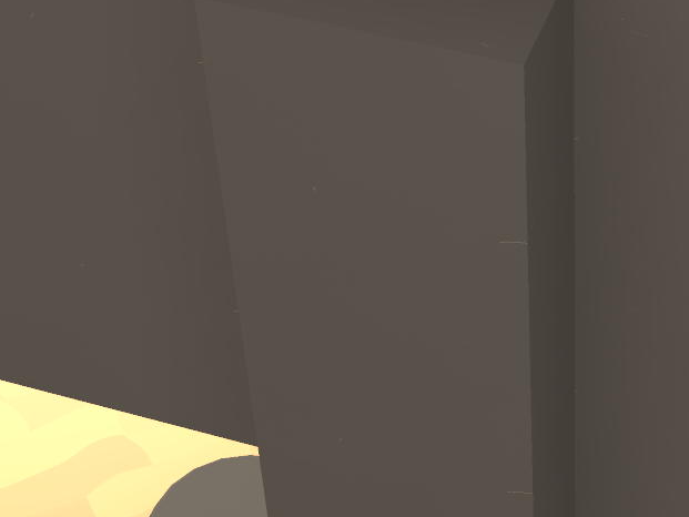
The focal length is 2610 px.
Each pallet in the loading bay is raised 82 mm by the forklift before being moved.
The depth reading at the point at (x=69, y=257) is 519 mm.
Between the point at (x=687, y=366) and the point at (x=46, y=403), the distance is 294 mm.
